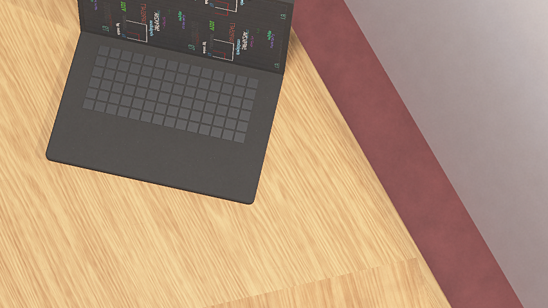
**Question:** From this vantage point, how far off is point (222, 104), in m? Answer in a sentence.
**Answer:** It's about 2.2 metres away.

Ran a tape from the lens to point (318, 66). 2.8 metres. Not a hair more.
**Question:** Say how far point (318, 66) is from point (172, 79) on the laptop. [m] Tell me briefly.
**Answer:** 0.8 metres

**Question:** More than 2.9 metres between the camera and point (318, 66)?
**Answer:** No

